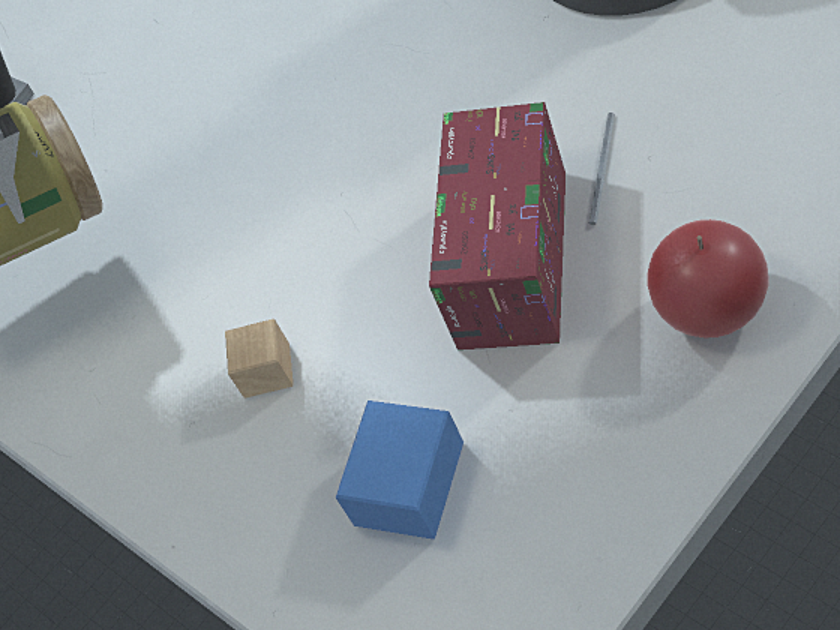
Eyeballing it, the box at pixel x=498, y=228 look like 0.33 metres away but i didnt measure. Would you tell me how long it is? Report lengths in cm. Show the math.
Depth ≈ 98.8 cm
Opposite edges: (493, 347), (502, 107)
Size in the image = √((502 − 493)² + (347 − 107)²) = 240 px
Focal length ≈ 1670 px
Actual size = depth × size in the image ÷ focal length = 98.8 × 240 ÷ 1670 = 14.2 cm
